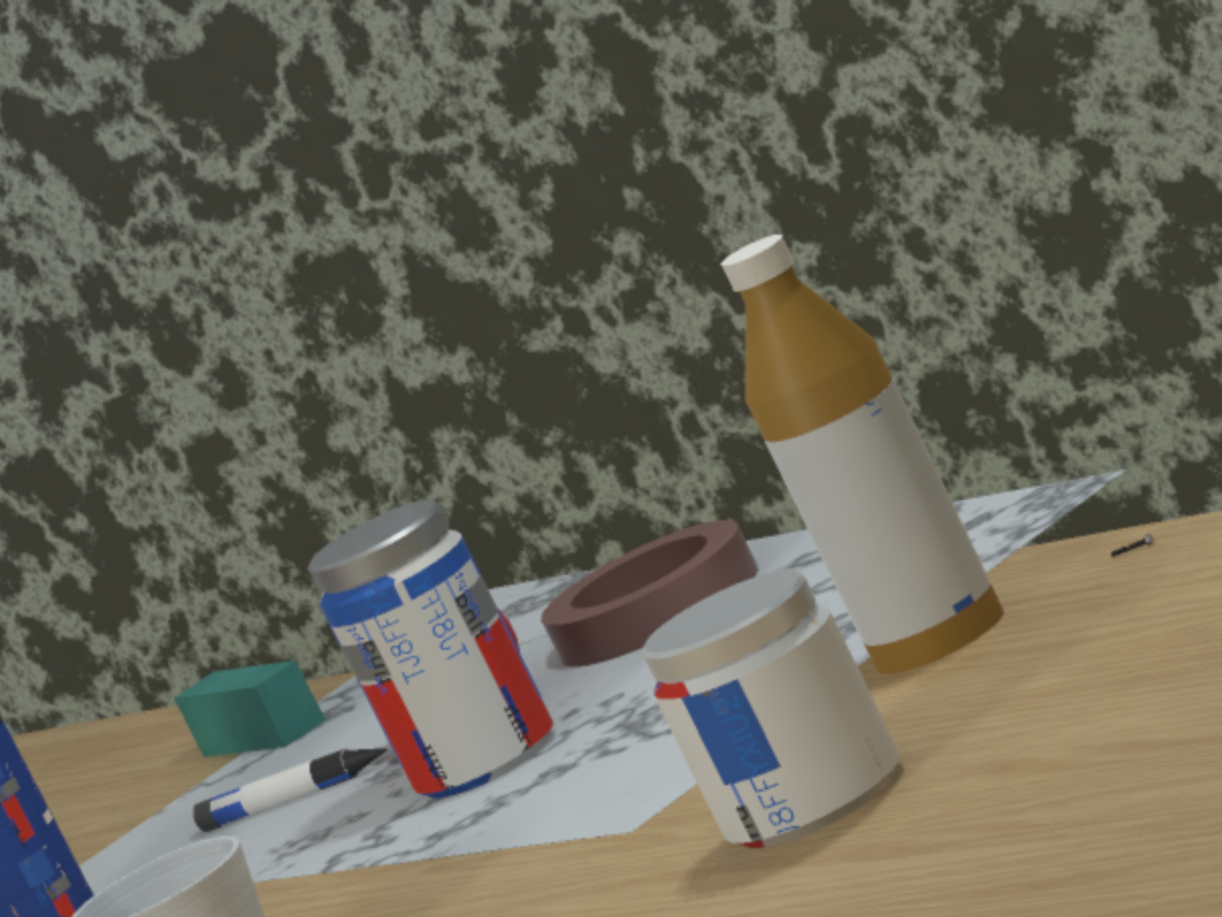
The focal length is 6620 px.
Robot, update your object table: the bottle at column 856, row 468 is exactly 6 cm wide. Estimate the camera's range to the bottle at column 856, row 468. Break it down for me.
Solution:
Real size = 6.0 cm (given)
Endpoints: (786, 480), (911, 419)
Size in the image = √((911 - 786)² + (480 - 419)²) = 139 px
Distance = focal length · real size / size in the image = 6620 · 6.0 / 139 = 285.8 cm
